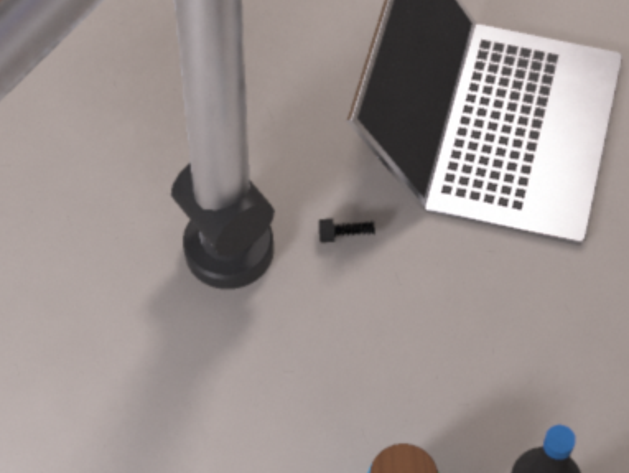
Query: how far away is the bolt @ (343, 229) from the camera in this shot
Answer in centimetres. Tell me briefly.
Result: Estimated at 186 centimeters.
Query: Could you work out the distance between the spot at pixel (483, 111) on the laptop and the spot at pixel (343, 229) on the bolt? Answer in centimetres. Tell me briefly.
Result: Around 27 centimeters.
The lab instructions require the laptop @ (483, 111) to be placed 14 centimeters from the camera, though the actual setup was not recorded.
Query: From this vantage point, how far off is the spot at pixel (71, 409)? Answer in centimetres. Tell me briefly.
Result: It's about 177 centimeters away.
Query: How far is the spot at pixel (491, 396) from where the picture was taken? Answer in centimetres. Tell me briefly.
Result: 176 centimeters from the camera.
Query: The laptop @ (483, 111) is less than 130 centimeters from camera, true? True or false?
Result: False.
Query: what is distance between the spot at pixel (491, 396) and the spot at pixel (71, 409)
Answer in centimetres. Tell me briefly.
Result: About 52 centimeters, straight-line.
